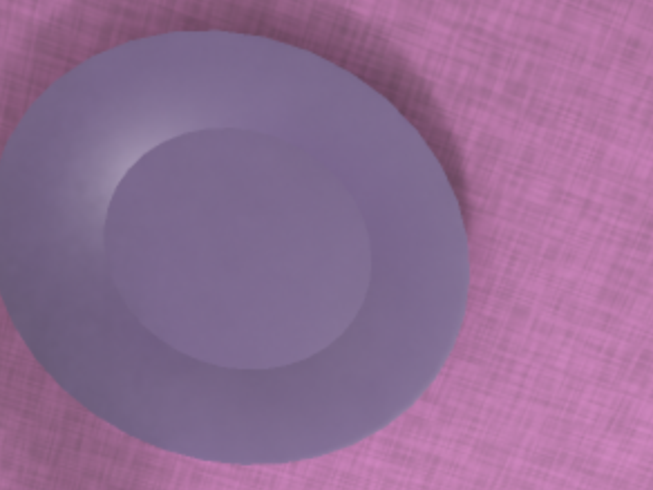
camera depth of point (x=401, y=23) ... 41.6 cm
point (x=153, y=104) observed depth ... 43.8 cm
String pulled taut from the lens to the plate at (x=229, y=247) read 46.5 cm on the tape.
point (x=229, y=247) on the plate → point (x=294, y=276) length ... 2.9 cm
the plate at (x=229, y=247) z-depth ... 46.5 cm
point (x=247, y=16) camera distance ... 42.7 cm
